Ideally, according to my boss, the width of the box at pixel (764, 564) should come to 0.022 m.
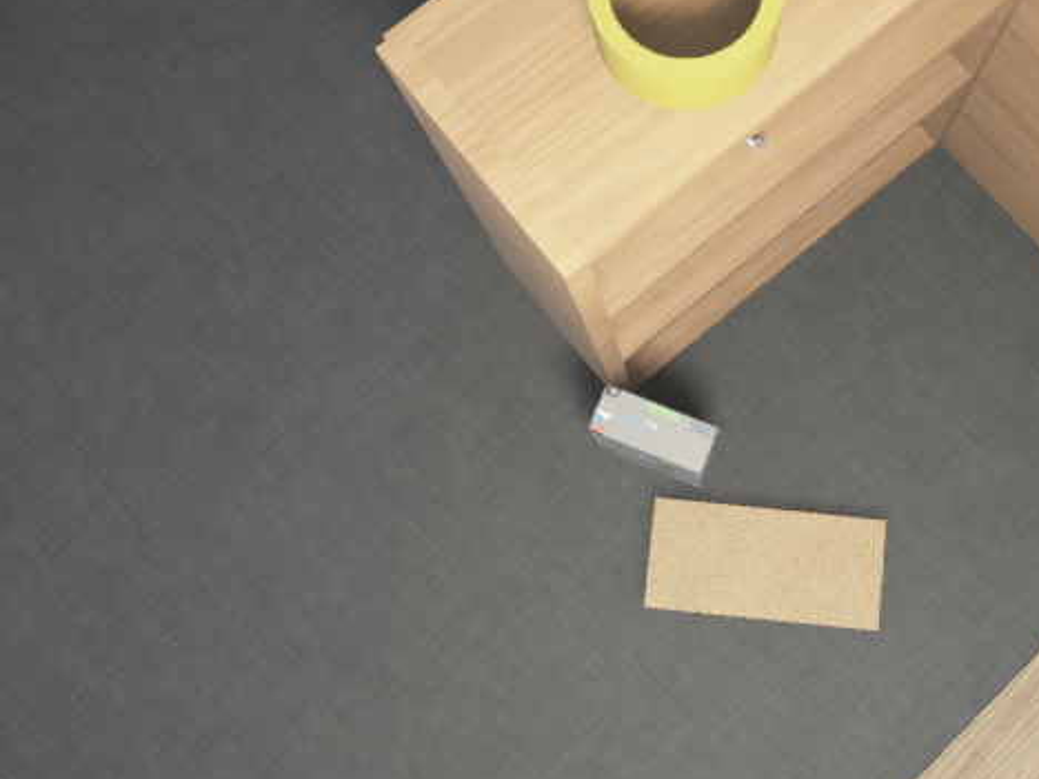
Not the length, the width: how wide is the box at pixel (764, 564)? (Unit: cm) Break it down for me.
Distance ≈ 118.1 cm
Endpoints: (760, 619), (772, 508)
Size in the image = sqrt((772 - 760)^2 + (619 - 508)^2) = 112 px
Focal length ≈ 1430 px
True size = distance * size in the image / focal length = 118.1 * 112 / 1430 = 9.2 cm
